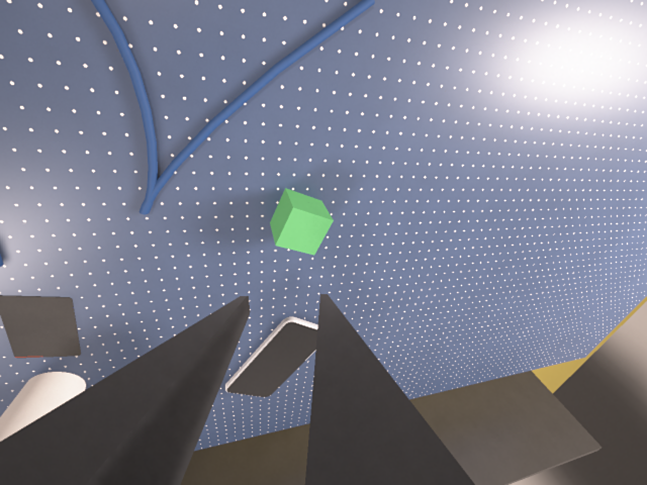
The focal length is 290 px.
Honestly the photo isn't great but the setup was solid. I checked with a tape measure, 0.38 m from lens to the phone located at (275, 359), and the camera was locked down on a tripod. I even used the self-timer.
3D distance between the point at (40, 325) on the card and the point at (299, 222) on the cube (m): 0.26
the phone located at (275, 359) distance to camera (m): 0.38
